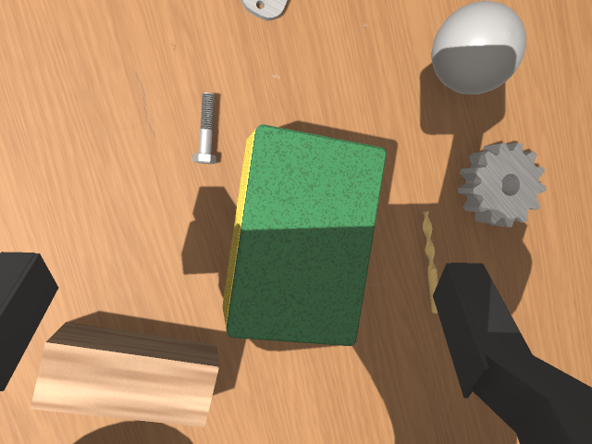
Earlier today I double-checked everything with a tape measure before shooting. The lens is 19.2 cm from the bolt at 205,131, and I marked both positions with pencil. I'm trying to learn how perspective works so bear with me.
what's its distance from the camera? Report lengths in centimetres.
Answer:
19.2 cm
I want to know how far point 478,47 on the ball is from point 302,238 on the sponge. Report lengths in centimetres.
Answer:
11.8 cm
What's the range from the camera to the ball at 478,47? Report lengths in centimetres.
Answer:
18.6 cm
